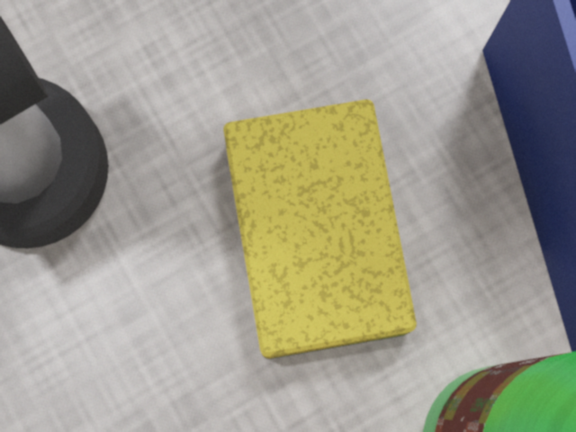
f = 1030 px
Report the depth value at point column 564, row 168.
That's 0.451 m.

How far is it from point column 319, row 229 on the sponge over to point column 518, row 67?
Roughly 0.119 m.

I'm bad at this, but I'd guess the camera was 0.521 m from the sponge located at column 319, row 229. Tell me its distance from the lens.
Looks like 0.485 m.

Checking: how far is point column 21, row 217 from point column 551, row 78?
Around 0.248 m.

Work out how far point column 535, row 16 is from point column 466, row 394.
roughly 0.162 m

